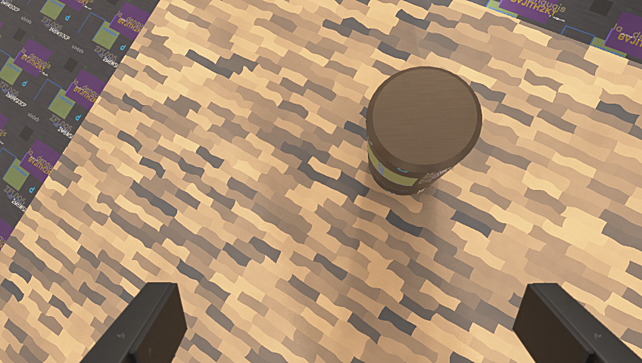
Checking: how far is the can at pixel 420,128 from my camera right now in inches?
7 inches

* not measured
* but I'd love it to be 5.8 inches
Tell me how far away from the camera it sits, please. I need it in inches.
7 inches

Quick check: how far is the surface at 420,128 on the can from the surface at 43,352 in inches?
17.2 inches

